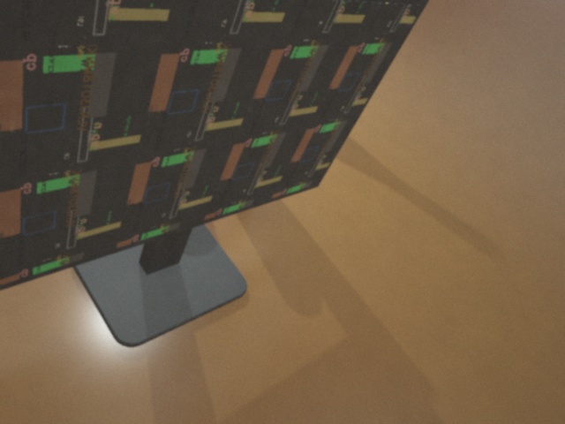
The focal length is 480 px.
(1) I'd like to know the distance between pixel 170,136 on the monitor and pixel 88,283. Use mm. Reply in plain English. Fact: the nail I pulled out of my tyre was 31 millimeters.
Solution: ~283 millimeters
